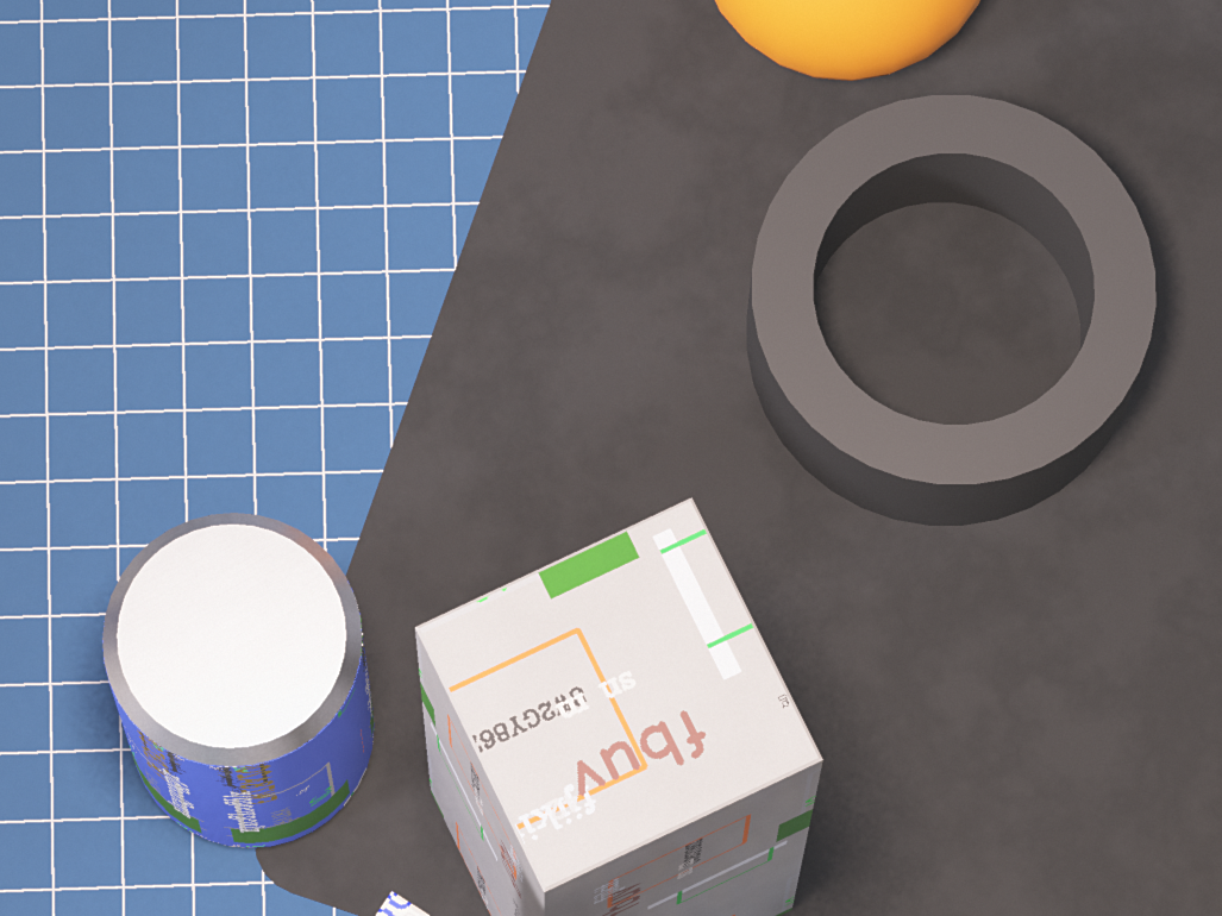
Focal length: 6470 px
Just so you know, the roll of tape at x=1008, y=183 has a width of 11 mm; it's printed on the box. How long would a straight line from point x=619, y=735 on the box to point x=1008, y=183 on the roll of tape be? 28 centimeters.
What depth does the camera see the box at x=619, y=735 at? 155 centimeters.
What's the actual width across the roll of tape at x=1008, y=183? Roughly 11 centimeters. The 11 mm figure must have the wrong number or unit.
